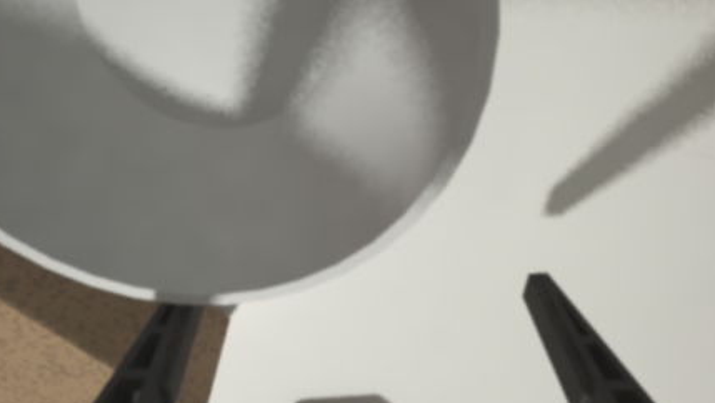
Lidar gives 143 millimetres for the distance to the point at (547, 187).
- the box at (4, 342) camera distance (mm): 121
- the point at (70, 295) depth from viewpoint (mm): 127
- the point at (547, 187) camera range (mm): 143
